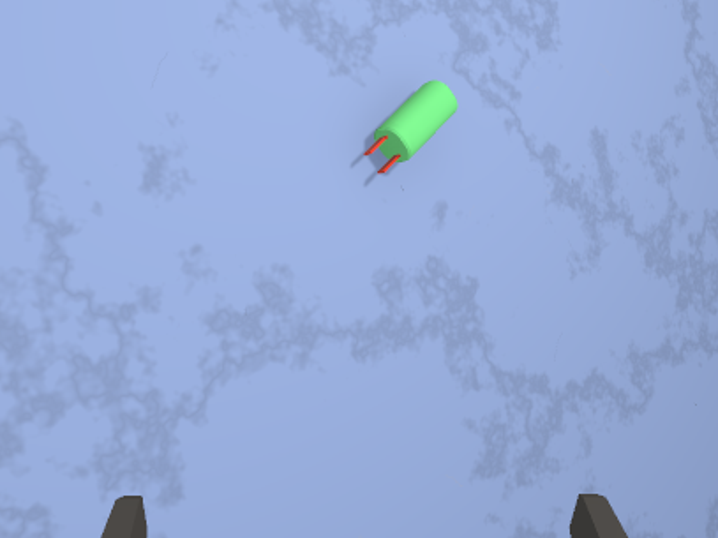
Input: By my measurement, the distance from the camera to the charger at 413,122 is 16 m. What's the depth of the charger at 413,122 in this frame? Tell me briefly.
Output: That 16 m doesn't fit this picture. I'd estimate 16.1 in.
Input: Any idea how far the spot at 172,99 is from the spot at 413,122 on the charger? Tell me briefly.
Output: Roughly 5.1 in in a straight line.
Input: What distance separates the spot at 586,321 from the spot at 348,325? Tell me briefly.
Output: I get 7.4 in.
